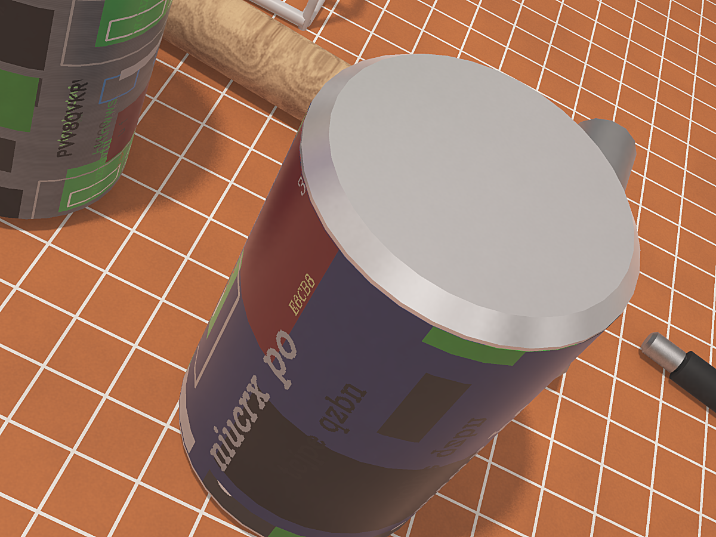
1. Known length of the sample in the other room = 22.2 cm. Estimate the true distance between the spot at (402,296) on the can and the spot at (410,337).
0.9 cm
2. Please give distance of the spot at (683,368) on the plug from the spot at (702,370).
0.6 cm
